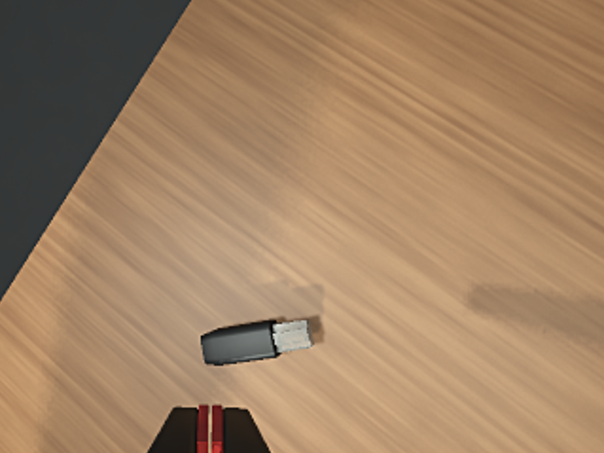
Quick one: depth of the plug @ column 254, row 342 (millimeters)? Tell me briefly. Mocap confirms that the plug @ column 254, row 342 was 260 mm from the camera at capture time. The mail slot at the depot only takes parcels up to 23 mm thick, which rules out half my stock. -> 260 mm from the camera.
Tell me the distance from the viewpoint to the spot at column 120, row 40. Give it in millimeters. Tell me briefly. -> The depth is 1186 mm.
